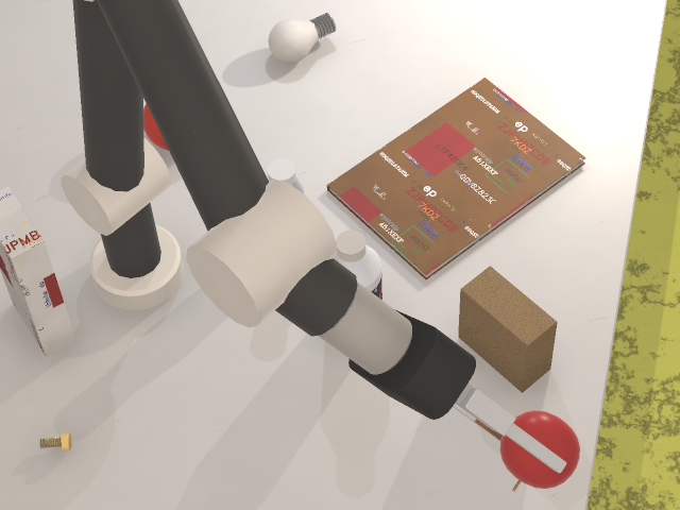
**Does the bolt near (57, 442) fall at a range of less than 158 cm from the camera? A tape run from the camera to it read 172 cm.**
nope

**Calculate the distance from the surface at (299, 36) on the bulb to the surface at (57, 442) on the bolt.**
64 cm

